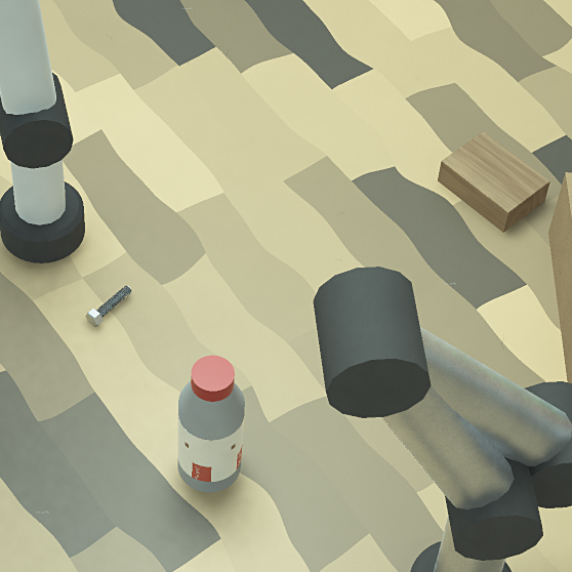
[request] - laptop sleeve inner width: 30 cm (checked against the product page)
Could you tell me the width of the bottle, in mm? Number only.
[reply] 45
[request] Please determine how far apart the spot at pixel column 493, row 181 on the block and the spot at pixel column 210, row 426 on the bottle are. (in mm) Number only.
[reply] 374
